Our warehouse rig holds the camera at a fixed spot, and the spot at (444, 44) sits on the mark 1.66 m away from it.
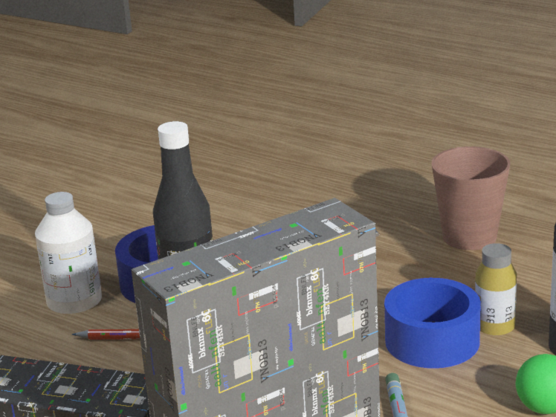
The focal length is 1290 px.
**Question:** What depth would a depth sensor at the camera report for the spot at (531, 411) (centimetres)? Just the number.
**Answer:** 97.2

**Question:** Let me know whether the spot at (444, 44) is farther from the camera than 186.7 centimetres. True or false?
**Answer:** false

